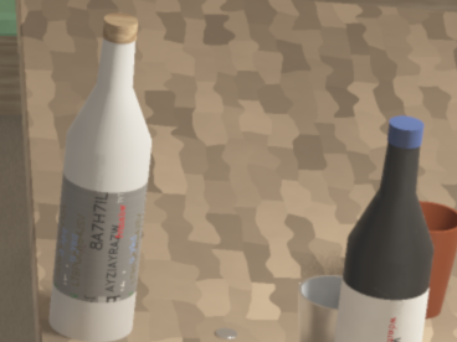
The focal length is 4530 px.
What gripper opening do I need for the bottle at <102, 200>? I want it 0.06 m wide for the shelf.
0.07 m.
